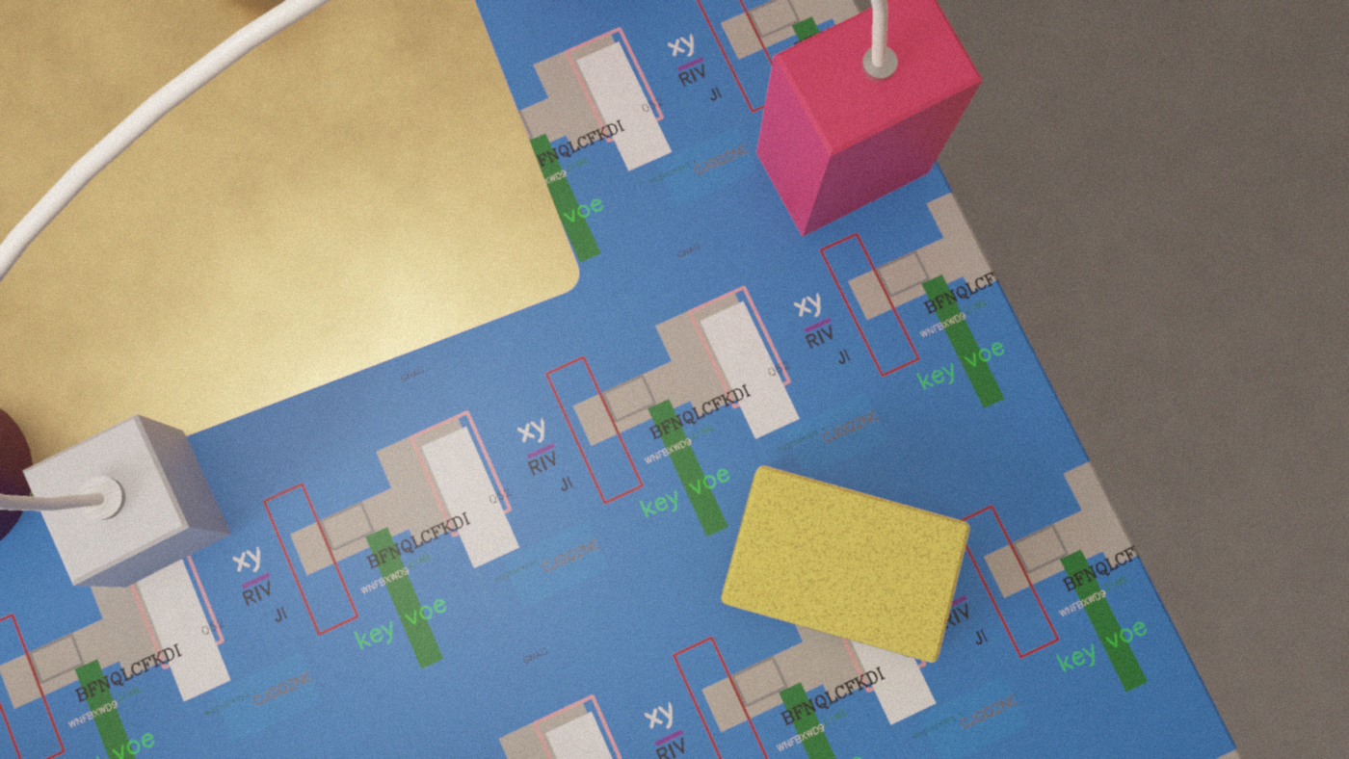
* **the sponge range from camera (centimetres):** 69.6
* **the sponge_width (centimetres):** 7.2
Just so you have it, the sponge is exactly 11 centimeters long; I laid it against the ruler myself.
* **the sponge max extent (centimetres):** 11
